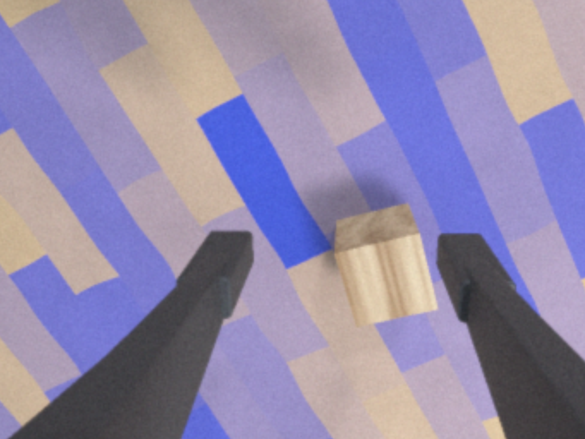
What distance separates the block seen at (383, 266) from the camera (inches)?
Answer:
6.7 inches.
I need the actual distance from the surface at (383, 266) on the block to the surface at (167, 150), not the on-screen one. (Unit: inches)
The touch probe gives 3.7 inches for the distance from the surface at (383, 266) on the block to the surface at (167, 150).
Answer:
3.7 inches.
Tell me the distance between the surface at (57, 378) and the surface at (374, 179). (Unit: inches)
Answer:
6.7 inches.
